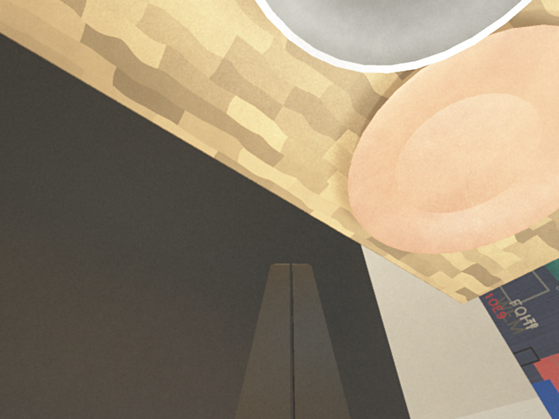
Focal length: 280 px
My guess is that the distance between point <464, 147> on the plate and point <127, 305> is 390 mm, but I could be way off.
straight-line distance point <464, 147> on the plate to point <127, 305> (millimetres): 298
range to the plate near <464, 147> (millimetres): 215
